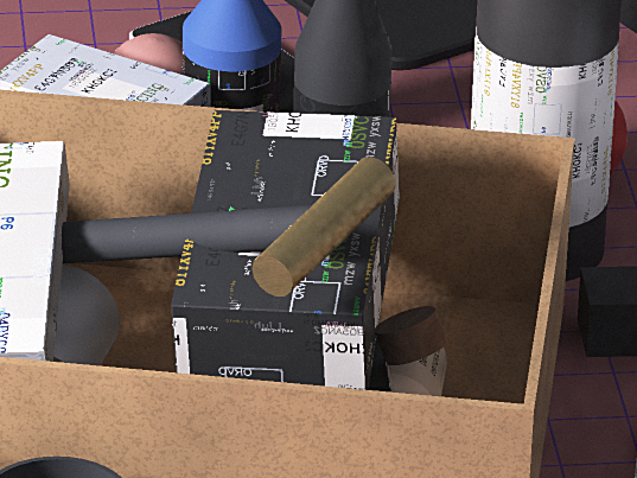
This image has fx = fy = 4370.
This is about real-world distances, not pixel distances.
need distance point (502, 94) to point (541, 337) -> 0.26 m
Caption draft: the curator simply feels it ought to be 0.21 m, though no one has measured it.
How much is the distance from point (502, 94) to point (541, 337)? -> 0.26 m
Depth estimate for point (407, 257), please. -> 2.69 m
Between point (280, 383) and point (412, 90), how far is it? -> 0.56 m
